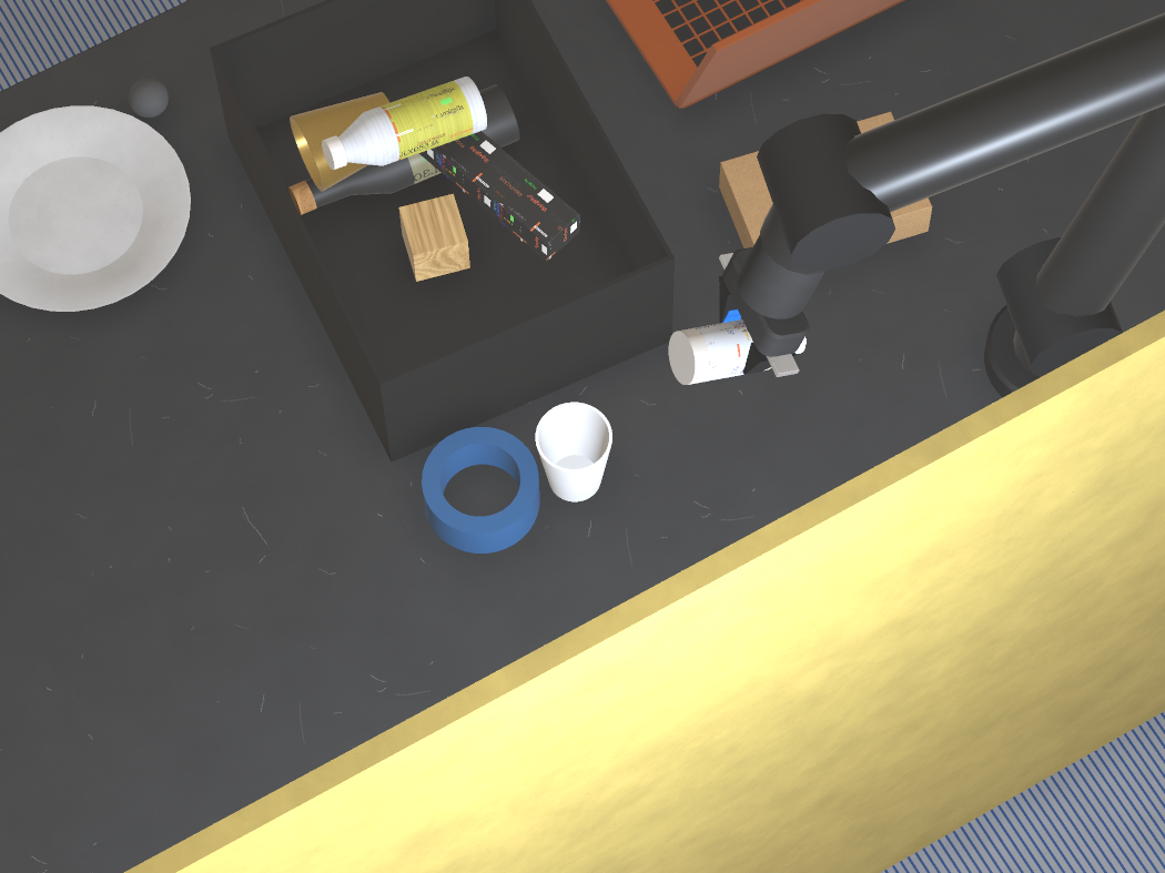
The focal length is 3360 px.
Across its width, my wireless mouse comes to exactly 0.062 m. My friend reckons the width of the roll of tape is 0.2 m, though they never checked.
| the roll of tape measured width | 0.1 m |
